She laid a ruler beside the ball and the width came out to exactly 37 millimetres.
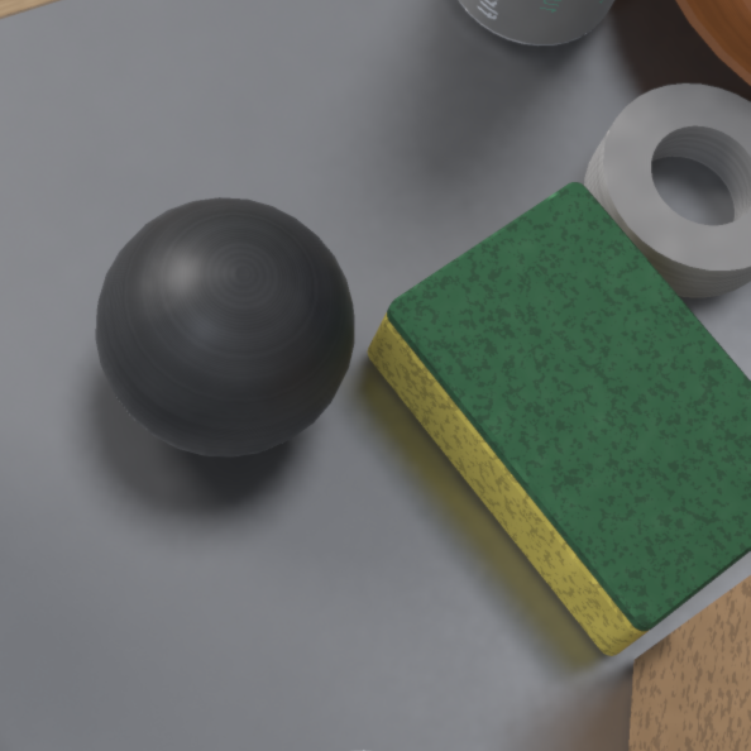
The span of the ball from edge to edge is 37 millimetres.
